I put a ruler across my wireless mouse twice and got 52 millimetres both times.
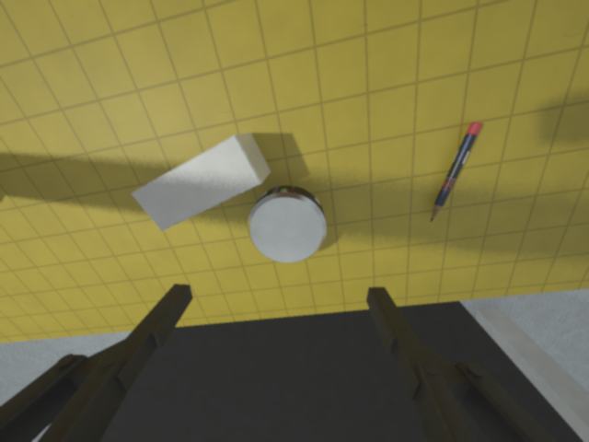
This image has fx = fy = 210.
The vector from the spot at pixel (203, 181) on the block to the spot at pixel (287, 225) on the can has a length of 88 millimetres.
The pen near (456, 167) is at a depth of 207 millimetres.
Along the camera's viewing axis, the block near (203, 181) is 180 millimetres out.
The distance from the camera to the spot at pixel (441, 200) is 222 millimetres.
